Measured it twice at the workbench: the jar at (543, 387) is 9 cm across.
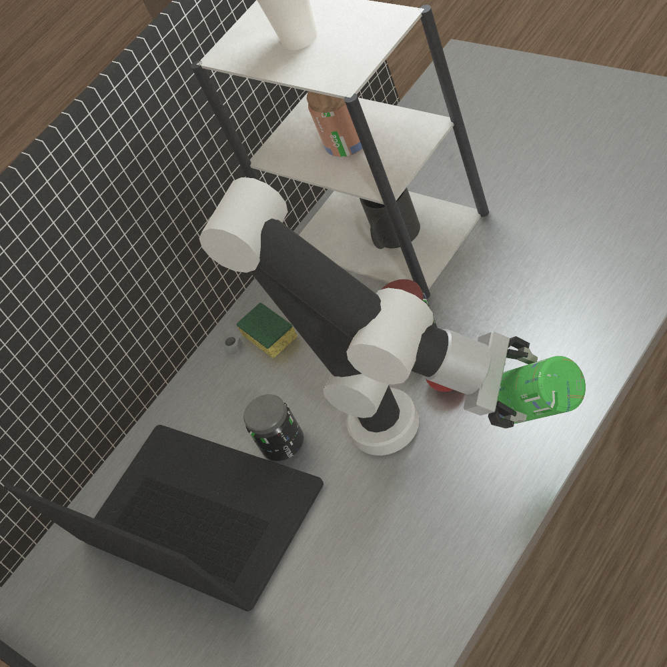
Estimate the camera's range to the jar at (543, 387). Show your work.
True span = 9.0 cm (your figure)
Opposite edges: (534, 362), (547, 415)
Span in pixels = √((547 − 534)² + (415 − 362)²) = 55 px
Focal length ≈ 1120 px
Distance from the camera = focal length × true span / span in pixels = 1120 × 9.0 / 55 = 183.3 cm
